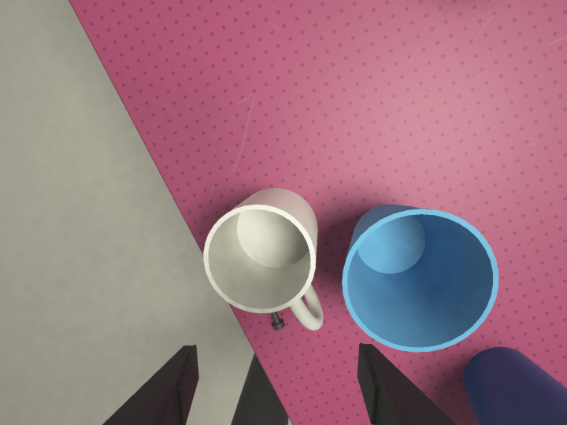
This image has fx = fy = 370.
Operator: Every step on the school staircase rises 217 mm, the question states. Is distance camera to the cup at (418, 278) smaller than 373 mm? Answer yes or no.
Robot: Yes.
